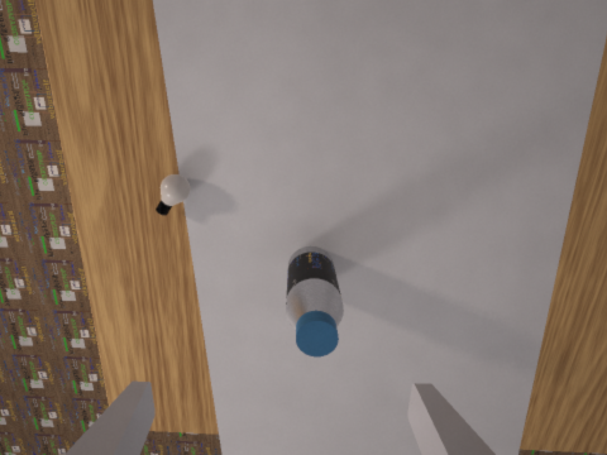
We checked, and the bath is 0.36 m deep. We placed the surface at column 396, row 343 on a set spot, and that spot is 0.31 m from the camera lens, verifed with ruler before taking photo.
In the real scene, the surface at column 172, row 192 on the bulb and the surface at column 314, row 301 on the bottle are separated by 0.12 m, point to point.
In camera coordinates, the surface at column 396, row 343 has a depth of 0.31 m.
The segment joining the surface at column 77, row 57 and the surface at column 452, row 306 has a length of 0.33 m.
